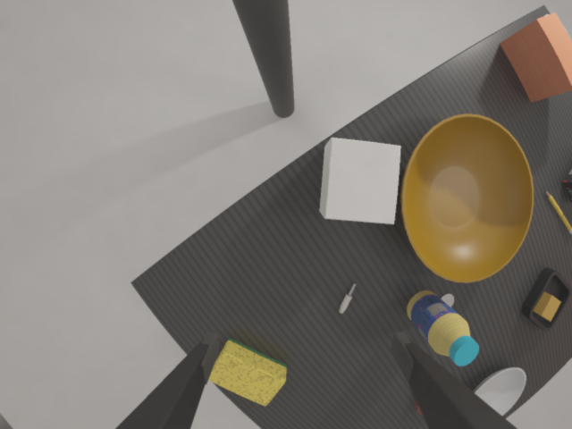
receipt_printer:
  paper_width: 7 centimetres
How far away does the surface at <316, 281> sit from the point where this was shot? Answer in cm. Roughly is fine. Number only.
35

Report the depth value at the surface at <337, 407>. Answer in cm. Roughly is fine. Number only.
37

